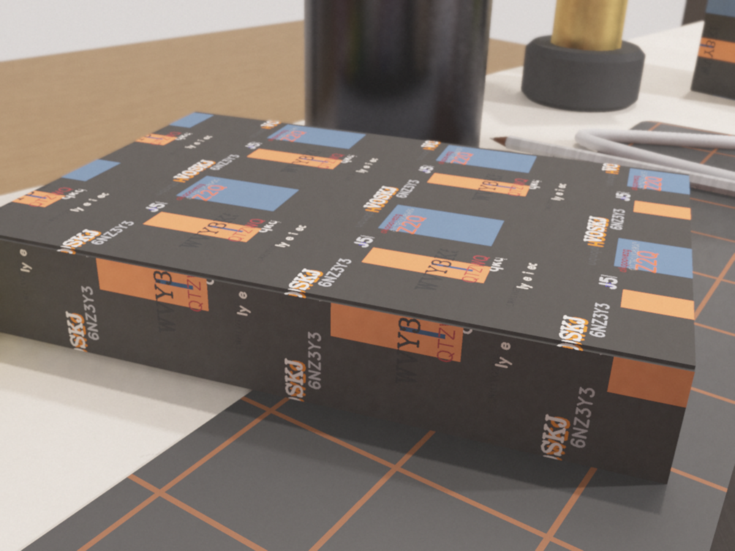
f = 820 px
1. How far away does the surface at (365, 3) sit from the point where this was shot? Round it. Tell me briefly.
About 0.34 meters from the camera.
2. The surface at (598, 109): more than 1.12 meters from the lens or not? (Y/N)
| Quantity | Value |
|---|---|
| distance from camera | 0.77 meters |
N
